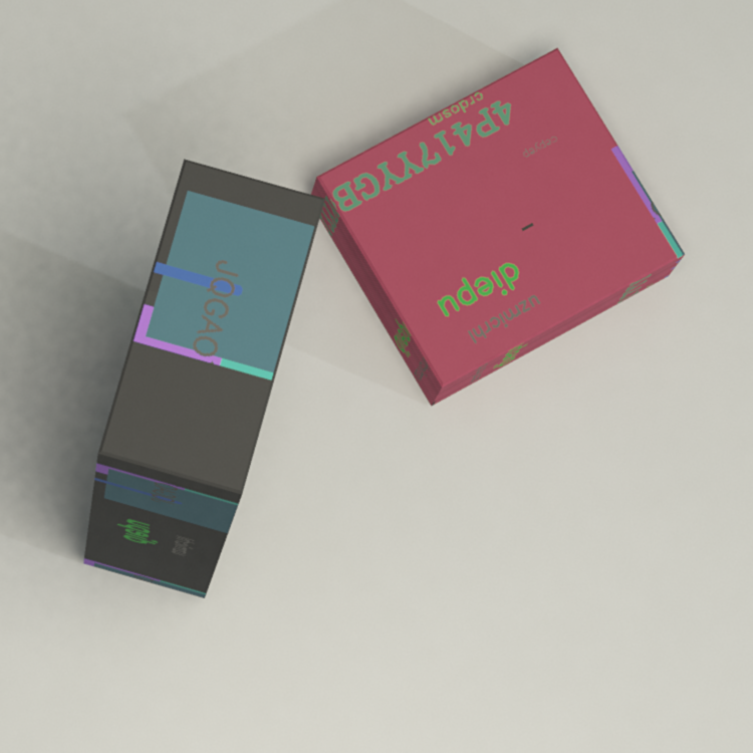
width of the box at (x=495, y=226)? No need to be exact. 0.09 metres
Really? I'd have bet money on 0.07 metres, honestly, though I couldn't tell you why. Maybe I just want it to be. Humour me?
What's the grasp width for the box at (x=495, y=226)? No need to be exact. 0.09 metres
